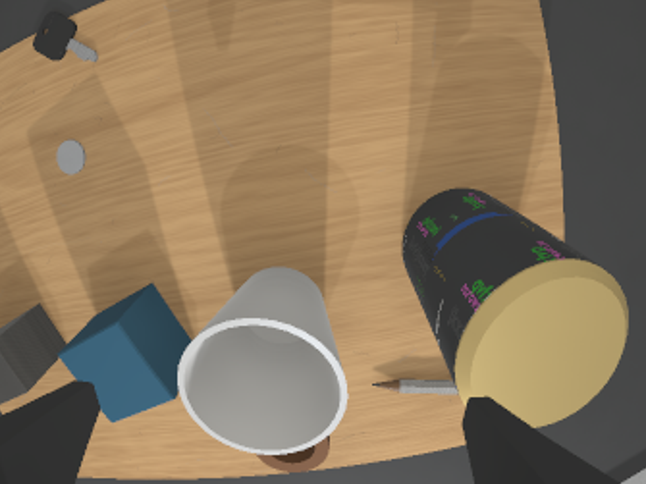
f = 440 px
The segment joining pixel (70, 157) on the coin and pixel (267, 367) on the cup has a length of 17 centimeters.
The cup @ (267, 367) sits 23 centimeters from the camera.
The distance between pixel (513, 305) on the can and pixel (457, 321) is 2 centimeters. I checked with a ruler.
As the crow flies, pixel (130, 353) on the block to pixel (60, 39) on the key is 18 centimeters.
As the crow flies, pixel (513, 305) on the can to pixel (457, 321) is 2 centimeters.
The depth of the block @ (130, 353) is 20 centimeters.
